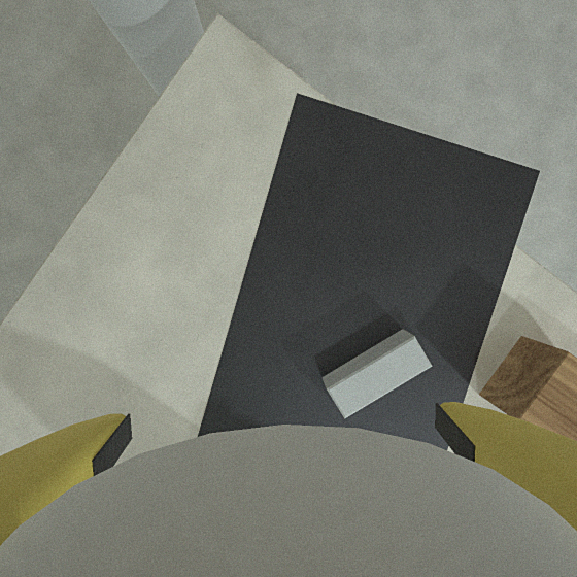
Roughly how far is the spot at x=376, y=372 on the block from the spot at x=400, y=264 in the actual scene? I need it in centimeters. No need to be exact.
9 centimeters

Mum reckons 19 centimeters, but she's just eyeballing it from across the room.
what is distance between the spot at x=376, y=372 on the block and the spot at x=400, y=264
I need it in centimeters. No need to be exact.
9 centimeters

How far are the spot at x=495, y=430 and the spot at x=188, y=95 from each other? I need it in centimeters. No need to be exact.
34 centimeters

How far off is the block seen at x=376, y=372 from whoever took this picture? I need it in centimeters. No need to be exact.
35 centimeters

